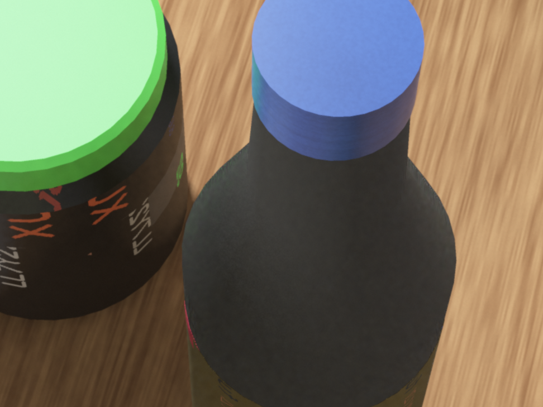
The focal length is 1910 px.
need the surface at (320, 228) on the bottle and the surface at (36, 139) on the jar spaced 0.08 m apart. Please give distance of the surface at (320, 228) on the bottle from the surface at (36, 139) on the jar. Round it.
roughly 0.13 m
